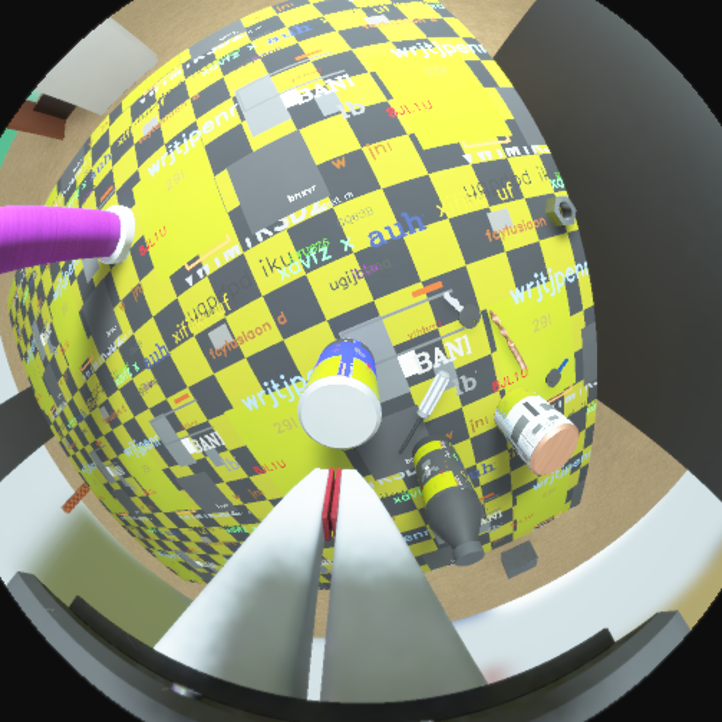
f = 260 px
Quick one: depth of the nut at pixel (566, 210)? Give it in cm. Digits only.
23.3
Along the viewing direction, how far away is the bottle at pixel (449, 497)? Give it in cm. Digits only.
23.8
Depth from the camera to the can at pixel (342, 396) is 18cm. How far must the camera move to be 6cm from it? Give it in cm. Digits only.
12
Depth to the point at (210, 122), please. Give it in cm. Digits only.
19.3
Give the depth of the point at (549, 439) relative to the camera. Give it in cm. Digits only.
21
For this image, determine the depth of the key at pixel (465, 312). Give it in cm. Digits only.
27.1
